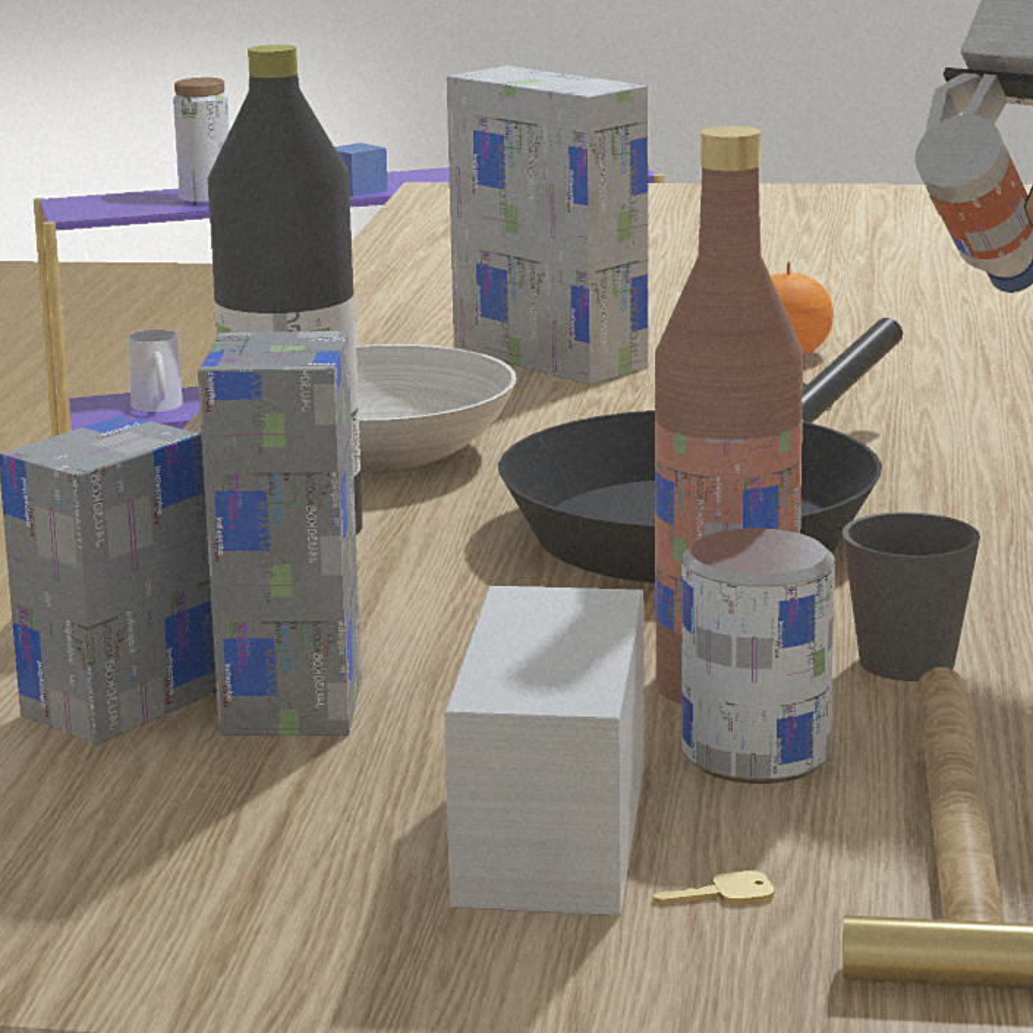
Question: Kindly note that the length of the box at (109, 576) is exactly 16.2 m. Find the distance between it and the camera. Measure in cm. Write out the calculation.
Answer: 16.2 m can't be right, so I'll go by the picture.
Actual size ≈ 16.2 cm
Edge pixels: (98, 424), (123, 731)
Size in the image = √((123 − 98)² + (731 − 424)²) = 308 px
Focal length ≈ 2460 px
Depth = focal length × actual size / size in the image = 2460 × 16.2 / 308 = 129.4 cm
